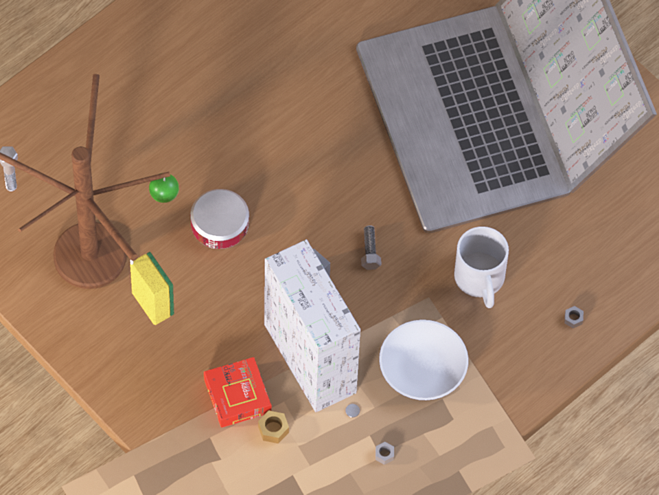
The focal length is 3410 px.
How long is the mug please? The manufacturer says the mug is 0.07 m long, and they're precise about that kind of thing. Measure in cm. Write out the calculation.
True size ≈ 7.0 cm (from the question)
Answer: 7.0 cm
